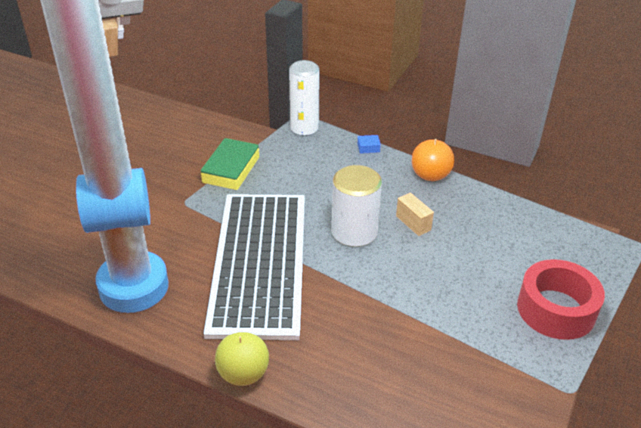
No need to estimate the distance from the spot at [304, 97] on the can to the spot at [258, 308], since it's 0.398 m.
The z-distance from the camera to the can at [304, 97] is 1.133 m.
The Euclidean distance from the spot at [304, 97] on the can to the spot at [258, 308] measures 0.398 m.
